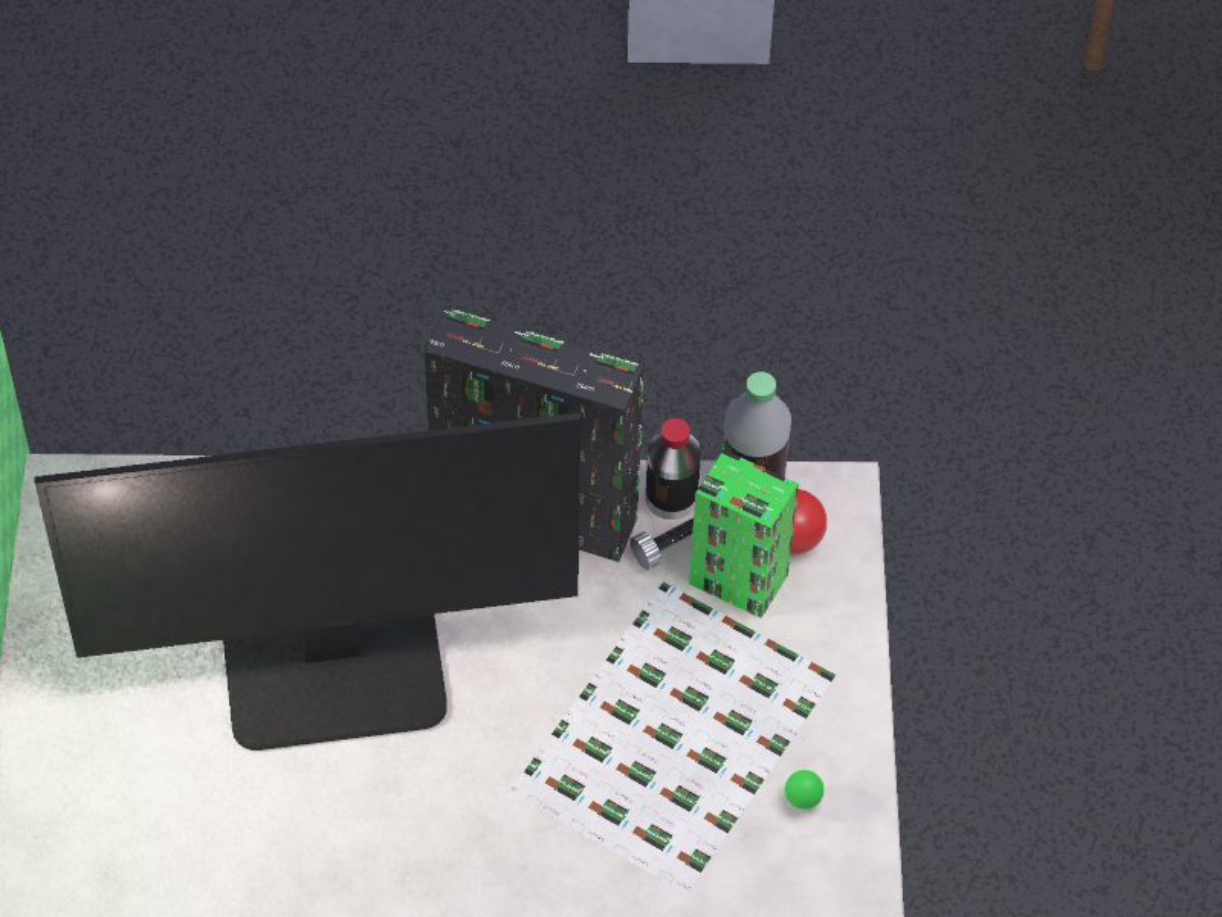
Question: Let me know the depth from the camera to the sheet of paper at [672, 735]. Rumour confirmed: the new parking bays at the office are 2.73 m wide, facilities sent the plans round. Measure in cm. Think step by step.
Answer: Physical size: about 20.9 cm
Edges: (592, 678), (755, 791)
Size in pixels = sqrt((755 - 592)^2 + (791 - 678)^2) = 198 px
Focal length: about 3160 px
Distance from the camera = focal length * physical size / size in pixels = 3160 * 20.9 / 198 = 333.6 cm
